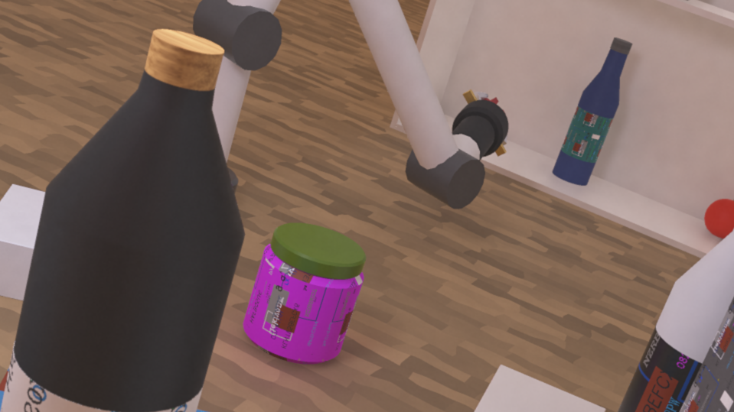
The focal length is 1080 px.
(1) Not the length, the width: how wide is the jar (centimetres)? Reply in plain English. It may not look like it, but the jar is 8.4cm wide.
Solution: According to the information above, 8.4cm.
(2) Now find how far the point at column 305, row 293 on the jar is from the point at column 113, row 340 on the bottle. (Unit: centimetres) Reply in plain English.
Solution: 41.2cm
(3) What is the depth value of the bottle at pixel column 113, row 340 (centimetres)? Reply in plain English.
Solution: 45.1cm.
